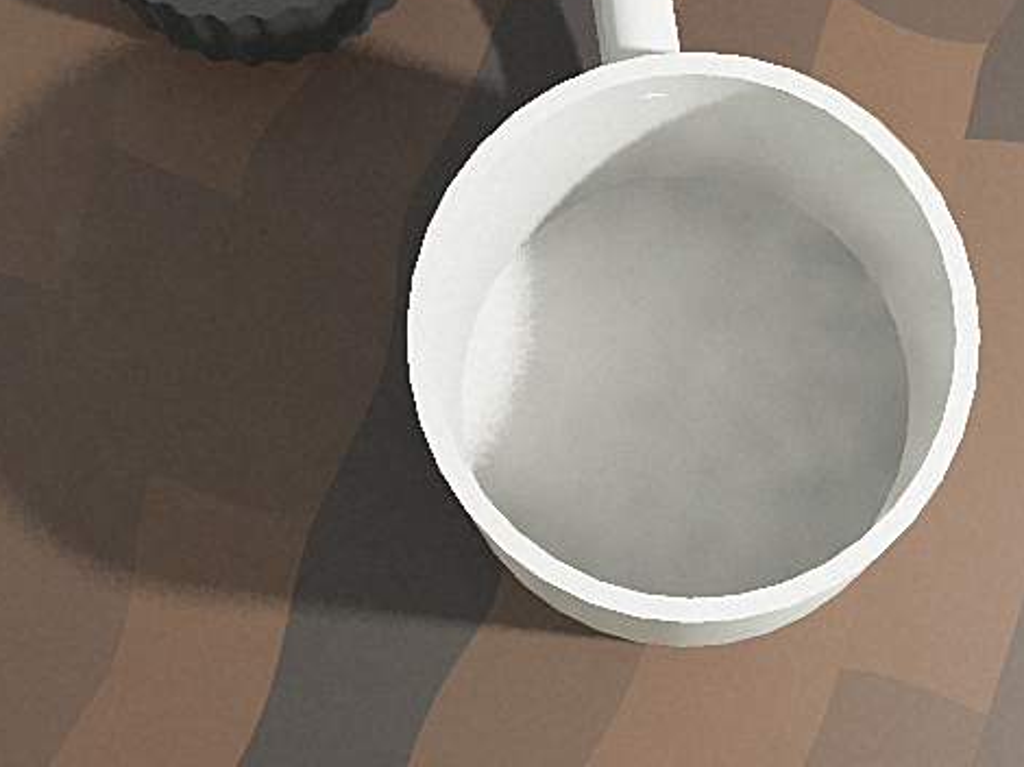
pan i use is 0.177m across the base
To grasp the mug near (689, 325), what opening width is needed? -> roughly 0.074m
